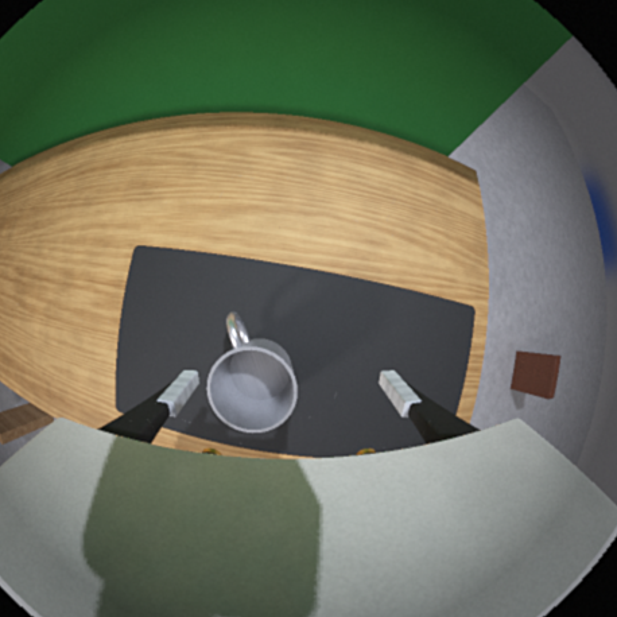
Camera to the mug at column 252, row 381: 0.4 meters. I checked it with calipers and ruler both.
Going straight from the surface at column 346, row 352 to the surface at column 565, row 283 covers 3.548 meters.
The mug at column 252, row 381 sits 0.4 meters from the camera.
